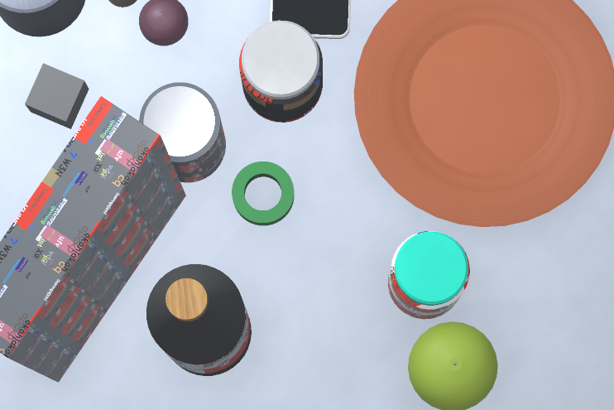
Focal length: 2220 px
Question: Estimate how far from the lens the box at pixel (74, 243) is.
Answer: 5.2 ft

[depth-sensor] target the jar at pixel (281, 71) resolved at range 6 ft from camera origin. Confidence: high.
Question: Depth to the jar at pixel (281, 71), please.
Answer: 6 ft

